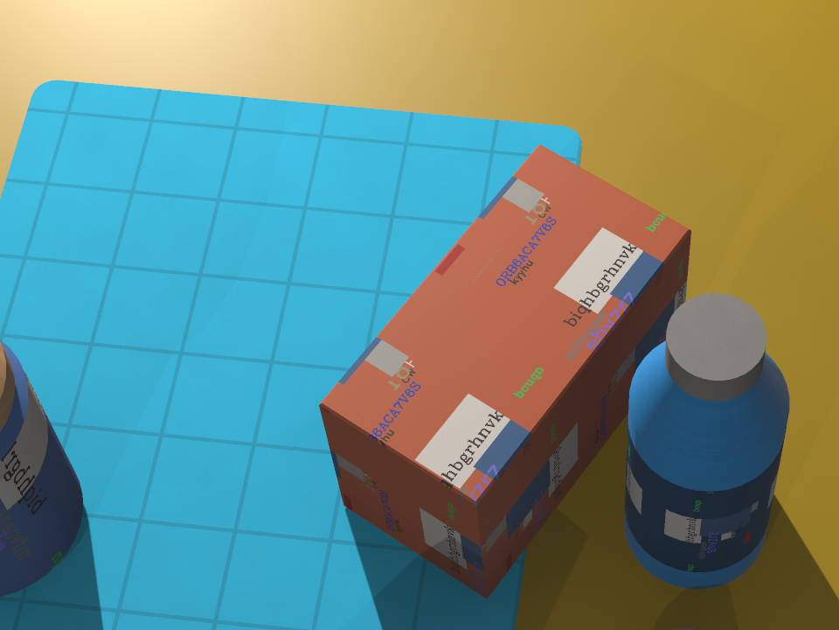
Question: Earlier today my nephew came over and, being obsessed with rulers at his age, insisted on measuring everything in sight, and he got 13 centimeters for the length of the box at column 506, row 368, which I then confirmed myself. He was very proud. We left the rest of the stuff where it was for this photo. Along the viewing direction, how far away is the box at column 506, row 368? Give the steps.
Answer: Real size = 13.0 cm (your figure)
Edges: (381, 530), (633, 198)
Size in pixels = sqrt((633 - 381)^2 + (530 - 198)^2) = 417 px
Focal length: about 2010 px
Distance from the camera = focal length * real size / size in pixels = 2010 * 13.0 / 417 = 62.7 cm
